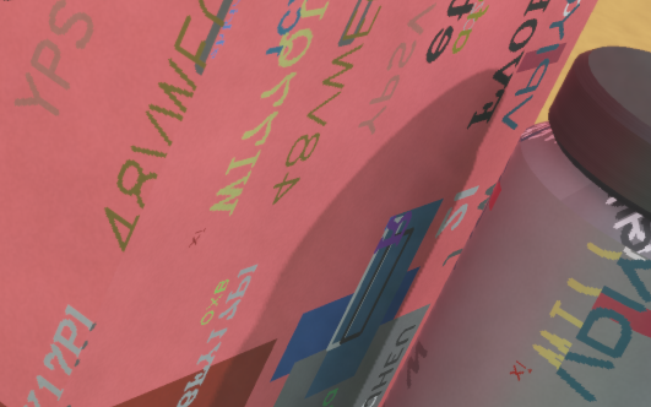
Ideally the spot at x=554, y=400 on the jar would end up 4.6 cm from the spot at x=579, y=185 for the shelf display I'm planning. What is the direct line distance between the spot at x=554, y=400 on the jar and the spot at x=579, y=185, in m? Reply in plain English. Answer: The distance from the spot at x=554, y=400 on the jar to the spot at x=579, y=185 is 0.04 meters.
